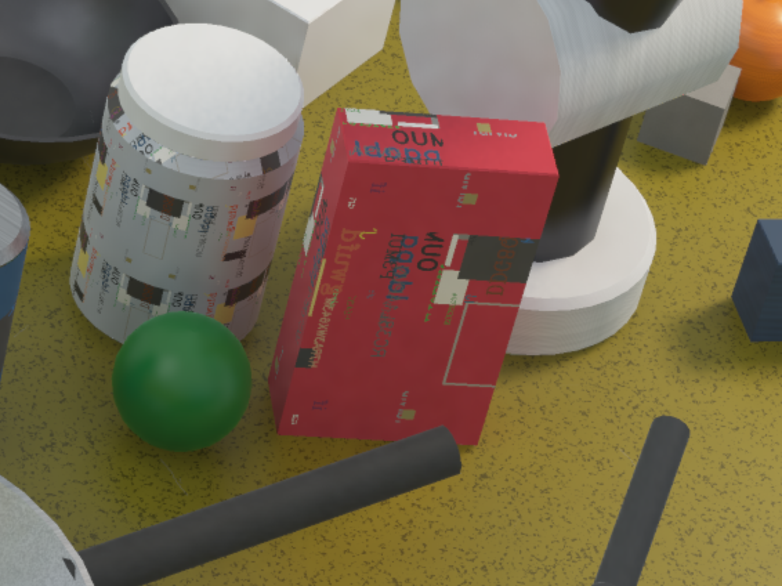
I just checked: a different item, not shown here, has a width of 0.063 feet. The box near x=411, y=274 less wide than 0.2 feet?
No

